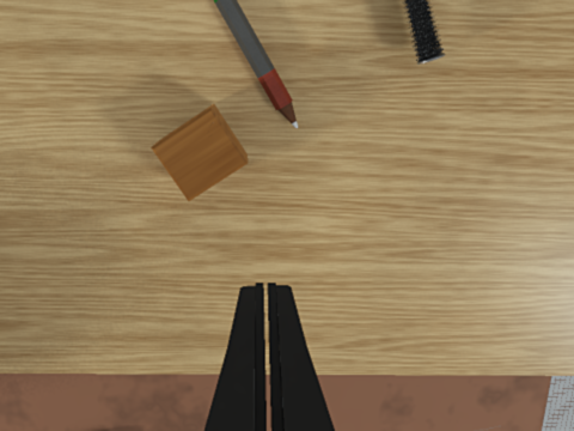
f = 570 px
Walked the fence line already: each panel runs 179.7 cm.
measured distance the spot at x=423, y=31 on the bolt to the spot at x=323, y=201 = 8.4 cm
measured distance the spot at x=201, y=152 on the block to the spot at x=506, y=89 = 13.8 cm
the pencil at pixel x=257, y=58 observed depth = 23.8 cm
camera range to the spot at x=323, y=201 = 26.4 cm
